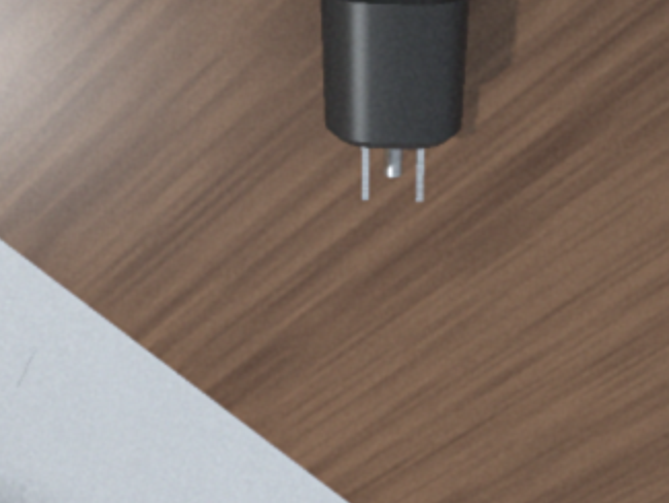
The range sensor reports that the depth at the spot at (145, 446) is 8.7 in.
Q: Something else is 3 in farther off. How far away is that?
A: 11.7 in
